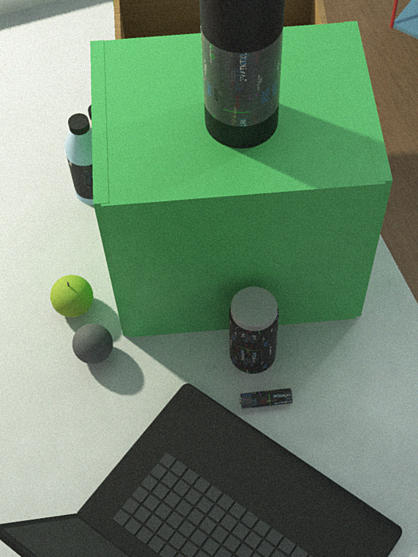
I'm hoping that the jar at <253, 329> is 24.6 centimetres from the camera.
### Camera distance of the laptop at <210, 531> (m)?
about 1.181 meters

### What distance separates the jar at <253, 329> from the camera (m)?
about 1.195 meters

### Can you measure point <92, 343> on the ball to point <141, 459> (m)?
about 0.17 meters

